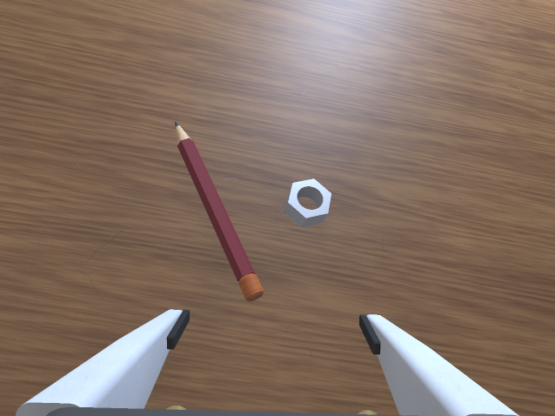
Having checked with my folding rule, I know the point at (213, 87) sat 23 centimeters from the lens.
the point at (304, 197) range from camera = 20.5 centimeters
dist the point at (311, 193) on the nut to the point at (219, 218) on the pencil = 4.8 centimeters
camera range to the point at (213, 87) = 23 centimeters
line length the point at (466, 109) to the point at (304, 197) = 12.9 centimeters
